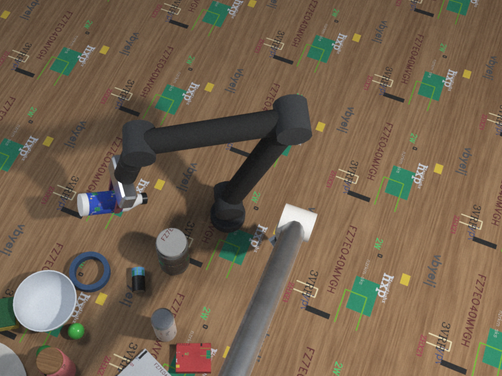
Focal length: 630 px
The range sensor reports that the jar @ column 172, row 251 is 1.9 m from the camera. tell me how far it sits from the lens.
1.9 m.
